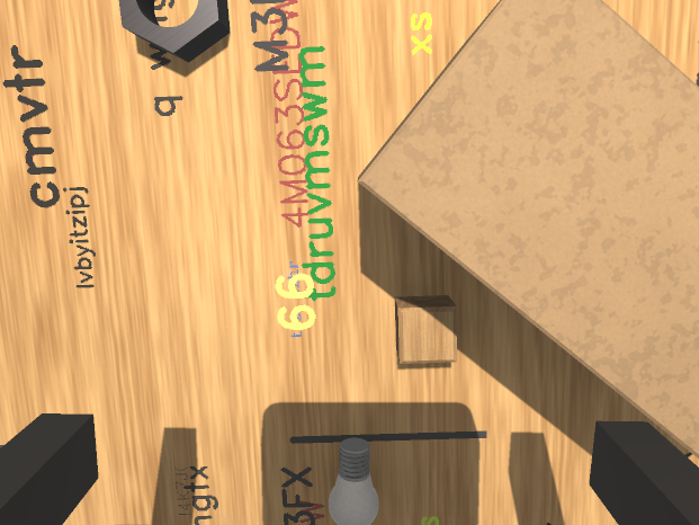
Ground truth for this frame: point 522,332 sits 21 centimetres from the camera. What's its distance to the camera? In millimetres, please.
210 millimeters
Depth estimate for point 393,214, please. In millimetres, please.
approx. 203 millimeters
